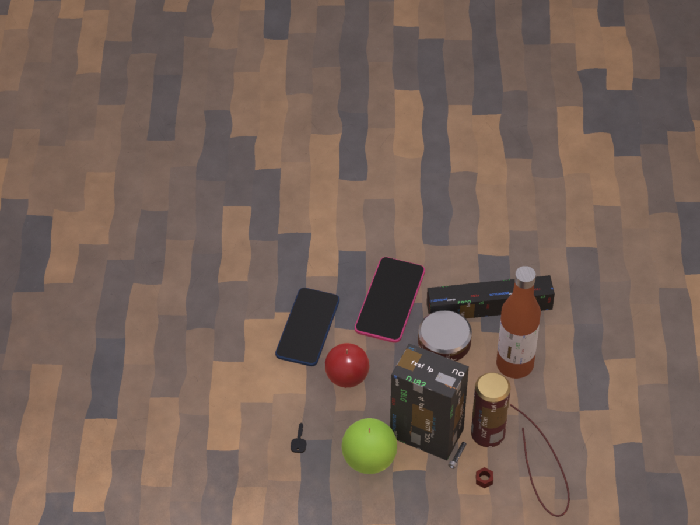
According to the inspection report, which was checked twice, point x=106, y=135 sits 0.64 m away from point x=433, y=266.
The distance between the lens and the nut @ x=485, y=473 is 2.72 m.
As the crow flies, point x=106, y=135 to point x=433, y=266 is 0.64 m.
